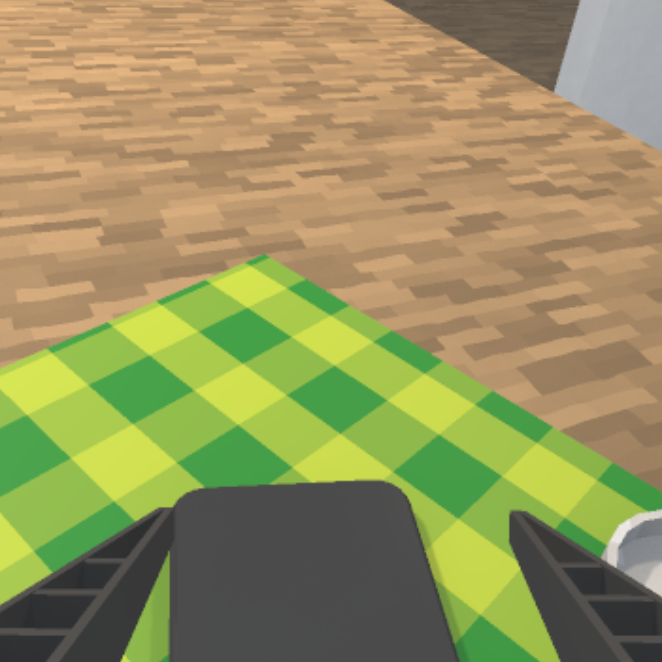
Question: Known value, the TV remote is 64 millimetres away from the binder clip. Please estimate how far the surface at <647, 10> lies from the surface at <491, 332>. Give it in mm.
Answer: 2384

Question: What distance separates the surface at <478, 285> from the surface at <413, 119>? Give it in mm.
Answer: 220

